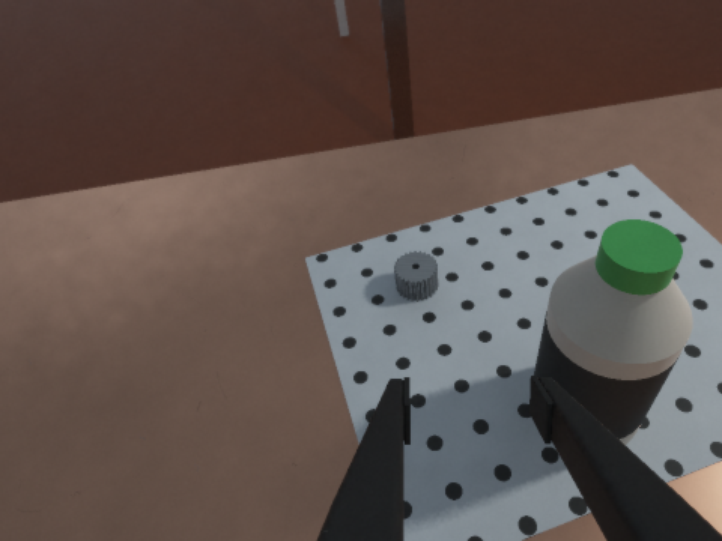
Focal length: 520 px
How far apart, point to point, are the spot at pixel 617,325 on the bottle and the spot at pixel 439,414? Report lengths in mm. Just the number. 127
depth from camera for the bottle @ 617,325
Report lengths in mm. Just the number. 206
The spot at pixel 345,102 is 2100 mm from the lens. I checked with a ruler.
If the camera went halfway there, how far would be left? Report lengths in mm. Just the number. 1050
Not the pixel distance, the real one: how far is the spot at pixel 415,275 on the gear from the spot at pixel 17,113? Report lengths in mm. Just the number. 2625
